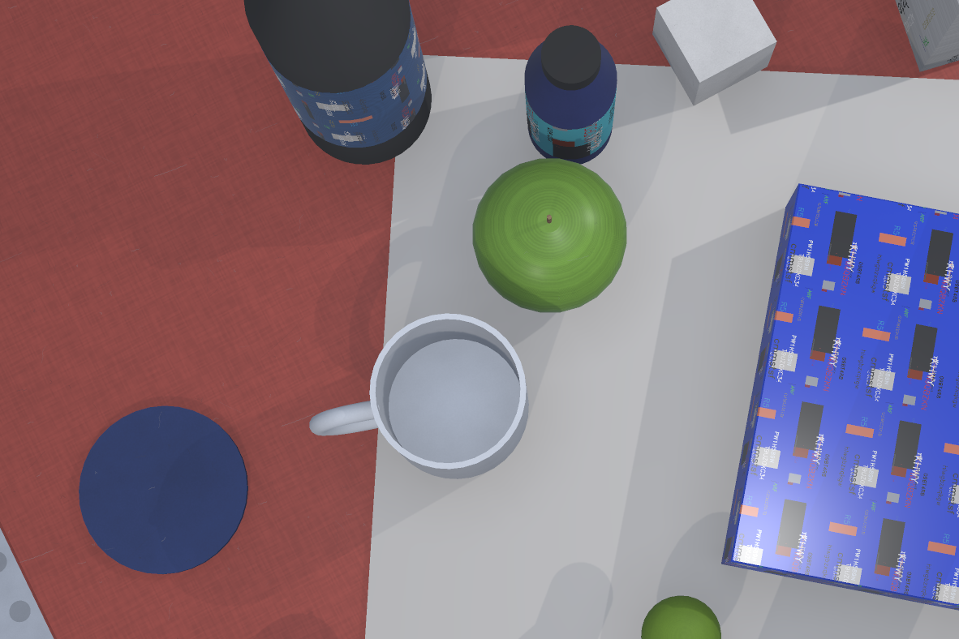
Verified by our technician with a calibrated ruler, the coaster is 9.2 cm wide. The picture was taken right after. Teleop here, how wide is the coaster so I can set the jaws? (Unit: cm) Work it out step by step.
Real size = 9.2 cm (your figure)
Answer: 9.2 cm
